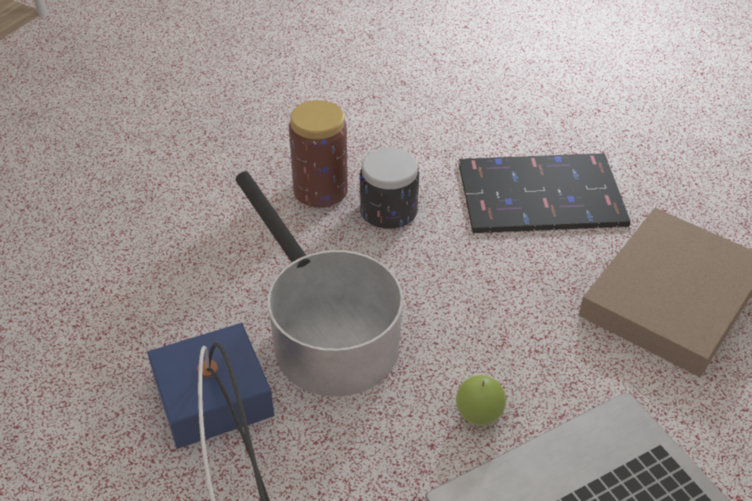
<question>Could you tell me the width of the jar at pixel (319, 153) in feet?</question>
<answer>0.3 ft.</answer>
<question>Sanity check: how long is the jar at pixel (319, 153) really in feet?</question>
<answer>0.5 ft.</answer>
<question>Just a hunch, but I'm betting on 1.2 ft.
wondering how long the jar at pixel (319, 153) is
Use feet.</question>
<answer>0.5 ft.</answer>
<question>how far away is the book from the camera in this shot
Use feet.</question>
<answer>4.8 ft.</answer>
